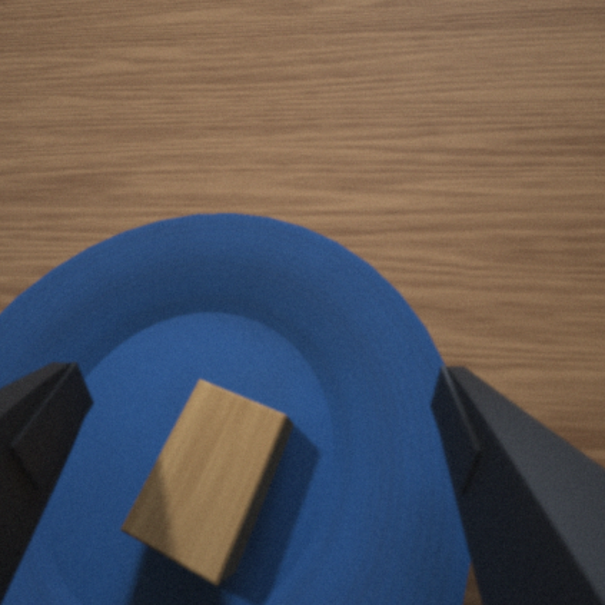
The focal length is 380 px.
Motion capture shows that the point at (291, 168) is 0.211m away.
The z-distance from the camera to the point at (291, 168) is 0.211m.
